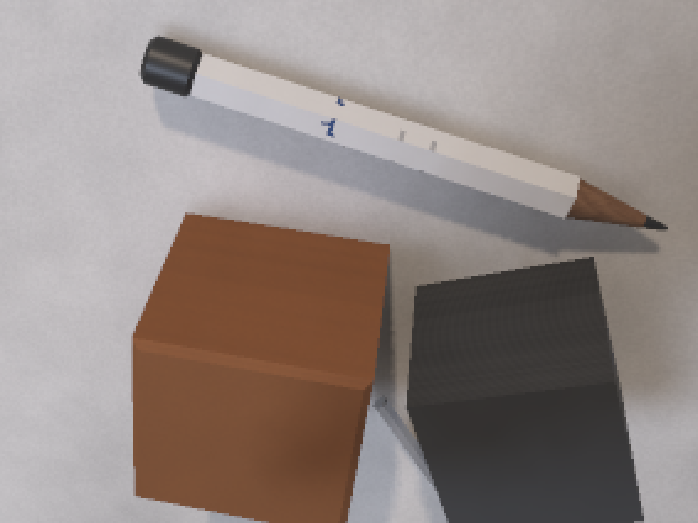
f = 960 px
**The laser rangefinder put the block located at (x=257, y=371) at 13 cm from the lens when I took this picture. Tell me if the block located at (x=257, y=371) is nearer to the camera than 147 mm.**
Yes.

